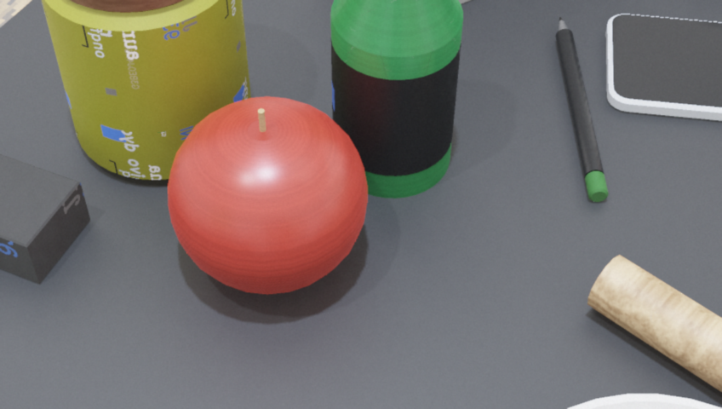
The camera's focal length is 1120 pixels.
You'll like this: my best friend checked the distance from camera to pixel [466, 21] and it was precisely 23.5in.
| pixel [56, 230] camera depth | 18.8in |
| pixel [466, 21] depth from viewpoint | 23.5in |
